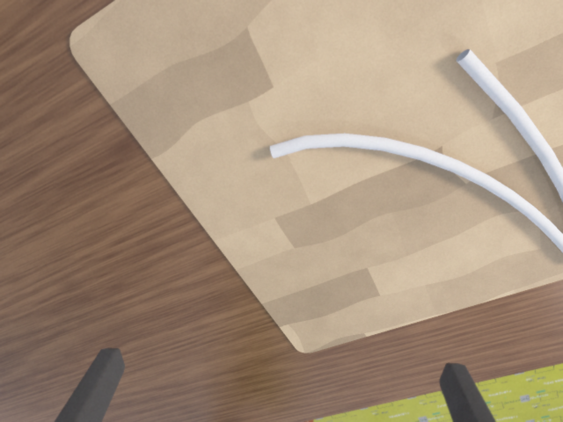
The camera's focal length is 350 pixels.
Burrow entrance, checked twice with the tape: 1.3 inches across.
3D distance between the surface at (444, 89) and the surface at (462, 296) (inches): 5.3
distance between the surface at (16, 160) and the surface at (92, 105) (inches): 2.2
